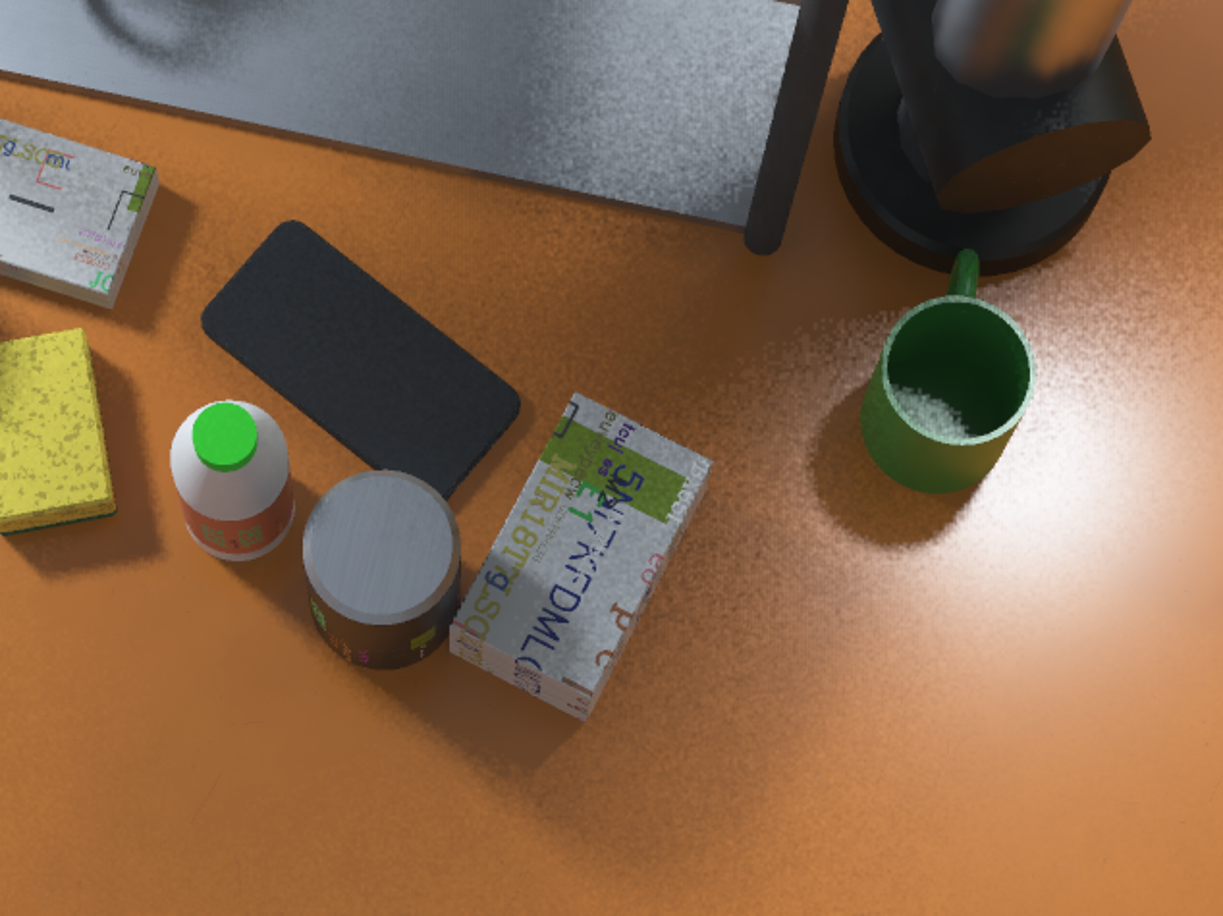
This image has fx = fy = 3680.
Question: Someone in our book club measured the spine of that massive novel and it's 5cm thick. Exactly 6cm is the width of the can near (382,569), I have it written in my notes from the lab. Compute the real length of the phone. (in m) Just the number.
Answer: 0.13

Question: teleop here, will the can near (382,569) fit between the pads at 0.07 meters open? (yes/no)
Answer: yes

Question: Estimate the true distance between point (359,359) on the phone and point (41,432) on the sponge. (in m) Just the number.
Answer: 0.14

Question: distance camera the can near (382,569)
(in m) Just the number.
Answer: 1.43

